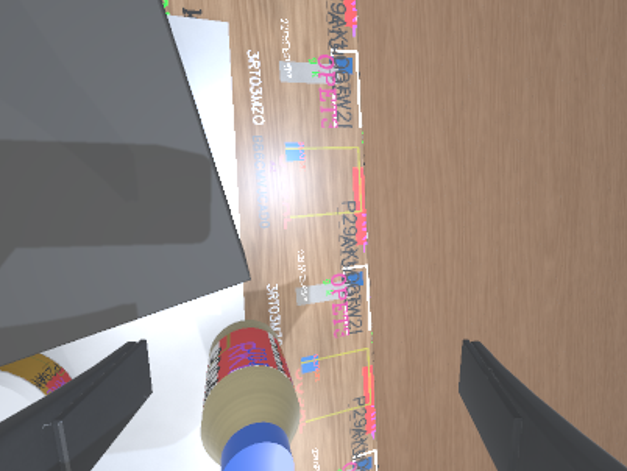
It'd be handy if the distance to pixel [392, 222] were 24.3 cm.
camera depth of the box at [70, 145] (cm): 15.1
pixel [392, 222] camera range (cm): 128.4
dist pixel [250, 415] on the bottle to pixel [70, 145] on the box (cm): 14
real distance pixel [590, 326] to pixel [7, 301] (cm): 215.3
